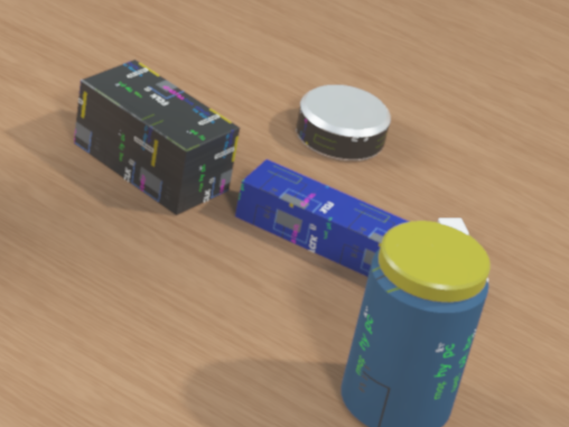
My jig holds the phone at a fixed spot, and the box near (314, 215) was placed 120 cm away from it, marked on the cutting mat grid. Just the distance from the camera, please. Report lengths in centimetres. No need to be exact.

That's 120 cm.

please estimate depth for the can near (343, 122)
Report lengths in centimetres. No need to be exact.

That's 132 cm.

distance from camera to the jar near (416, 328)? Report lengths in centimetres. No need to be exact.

The camera is 101 cm from the jar near (416, 328).

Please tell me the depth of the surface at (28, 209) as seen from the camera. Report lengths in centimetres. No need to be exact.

The camera is 120 cm from the surface at (28, 209).

